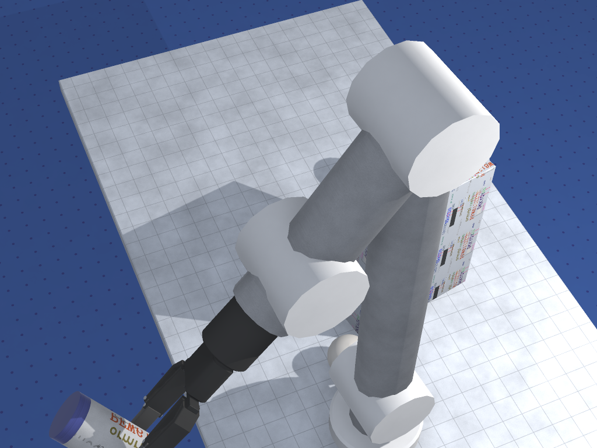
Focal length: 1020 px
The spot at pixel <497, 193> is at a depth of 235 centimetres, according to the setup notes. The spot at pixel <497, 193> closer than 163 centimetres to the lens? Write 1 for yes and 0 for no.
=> 0
